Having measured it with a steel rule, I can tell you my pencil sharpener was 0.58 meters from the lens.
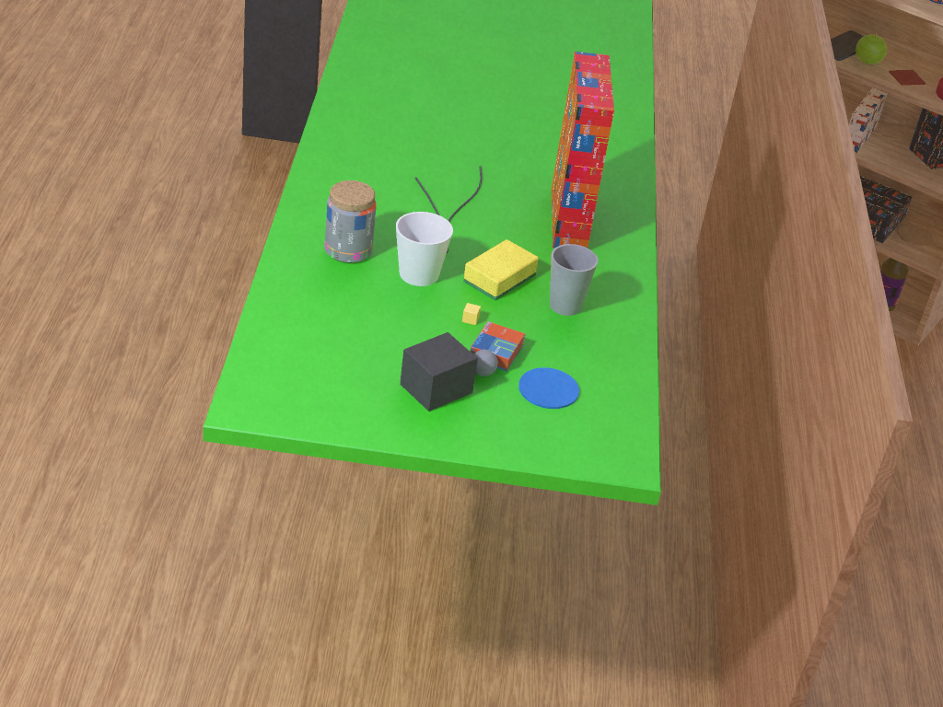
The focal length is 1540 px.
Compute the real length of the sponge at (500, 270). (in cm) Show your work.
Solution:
Depth ≈ 247.0 cm
Edge pixels: (472, 287), (528, 252)
Span in pixels = √((528 − 472)² + (287 − 252)²) = 66 px
True span = depth × span in pixels / focal length = 247.0 × 66 / 1540 = 10.6 cm
